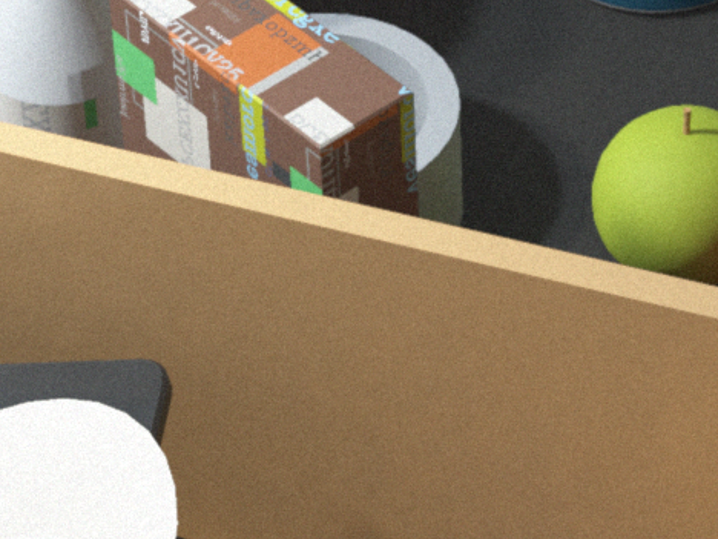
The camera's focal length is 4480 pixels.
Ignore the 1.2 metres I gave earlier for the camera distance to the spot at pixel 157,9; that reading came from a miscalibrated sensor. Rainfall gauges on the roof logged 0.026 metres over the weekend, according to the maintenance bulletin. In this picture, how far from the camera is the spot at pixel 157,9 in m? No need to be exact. 1.4 metres
